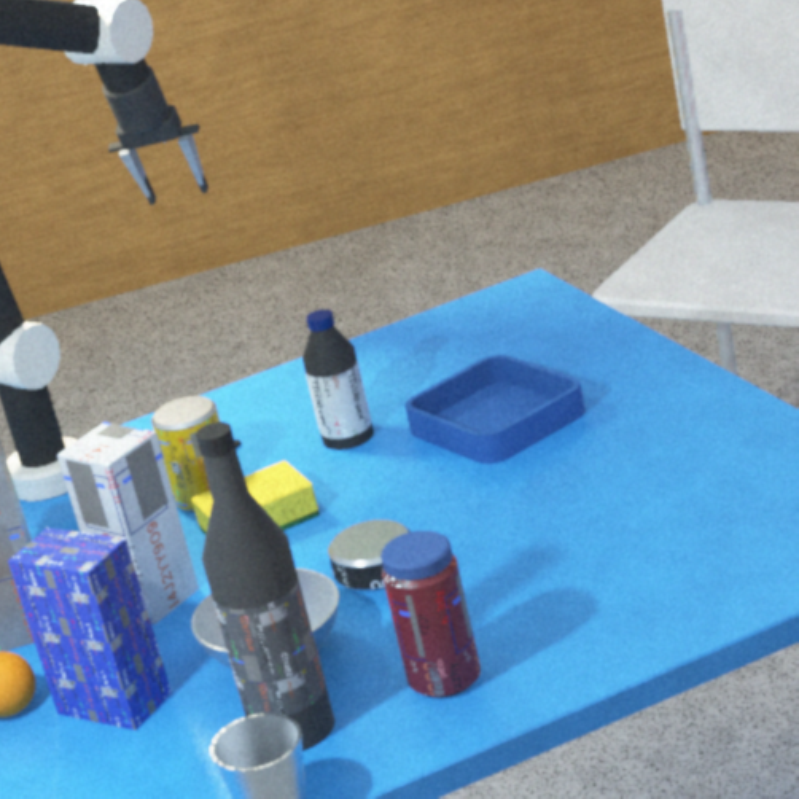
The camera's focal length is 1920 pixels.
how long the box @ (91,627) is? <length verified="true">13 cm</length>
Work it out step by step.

Real size = 13.0 cm (given)
So the length is 13.0 cm.
